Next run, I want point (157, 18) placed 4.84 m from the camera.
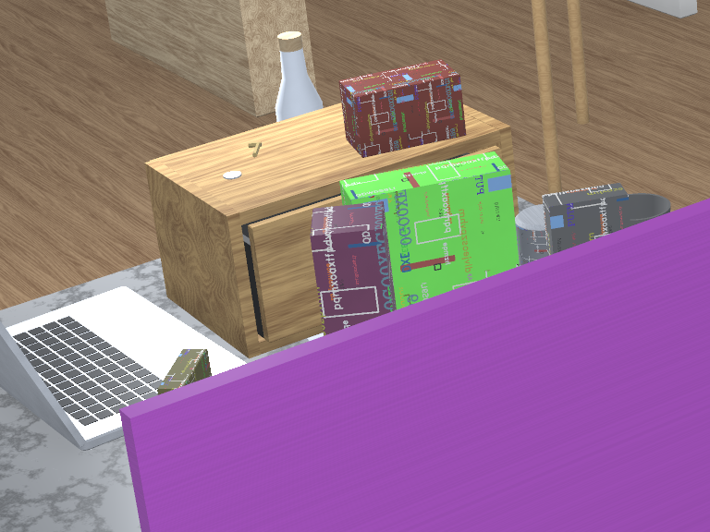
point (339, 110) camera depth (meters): 2.67
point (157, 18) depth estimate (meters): 5.38
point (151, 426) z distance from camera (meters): 1.68
